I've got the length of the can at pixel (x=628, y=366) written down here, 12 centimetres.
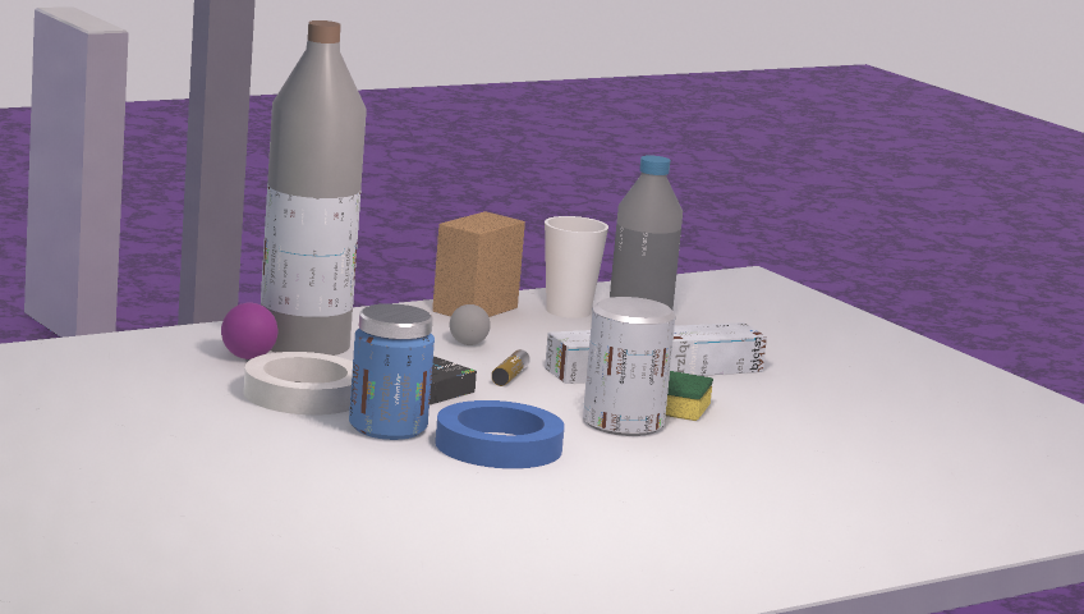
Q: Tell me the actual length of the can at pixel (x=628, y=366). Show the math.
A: True size: about 12.0 cm (given)
There's nothing to calculate: the length is 12.0 cm.
